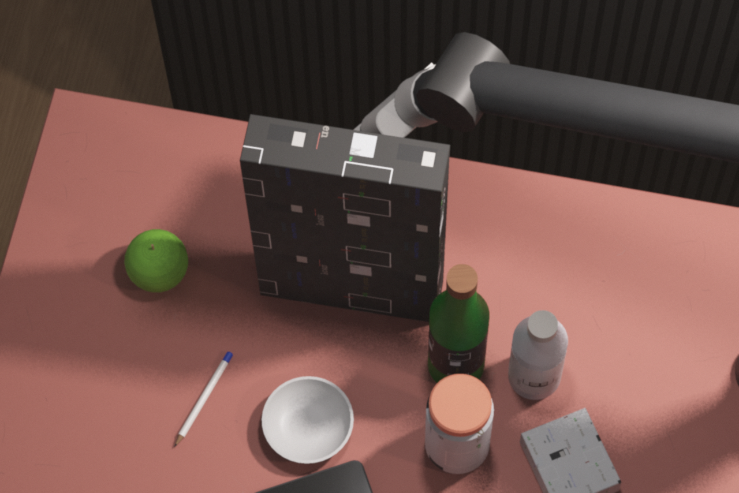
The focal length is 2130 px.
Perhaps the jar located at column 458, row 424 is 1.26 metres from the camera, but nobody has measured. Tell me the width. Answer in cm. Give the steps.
Distance from the camera: about 210.1 cm
Edges: (425, 422), (491, 425)
Span in pixels = sqrt((491 - 425)^2 + (425 - 422)^2) = 66 px
Actual span = distance from the camera * span in pixels / focal length = 210.1 * 66 / 2130 = 6.5 cm
